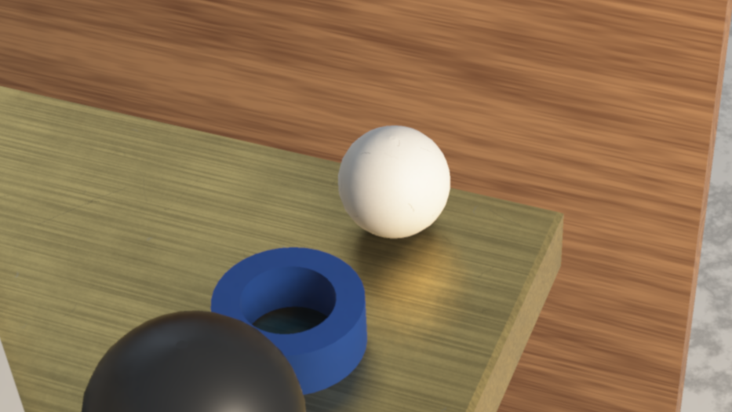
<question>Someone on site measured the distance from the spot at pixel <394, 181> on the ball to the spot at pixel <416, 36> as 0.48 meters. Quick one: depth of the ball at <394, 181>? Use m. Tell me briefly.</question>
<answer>0.764 meters from the camera.</answer>
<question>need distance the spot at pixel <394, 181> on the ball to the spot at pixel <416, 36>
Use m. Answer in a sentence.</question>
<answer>You said it's 0.48 meters.</answer>
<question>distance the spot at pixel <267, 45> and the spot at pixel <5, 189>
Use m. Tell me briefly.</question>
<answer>Straight line: 0.479 meters.</answer>
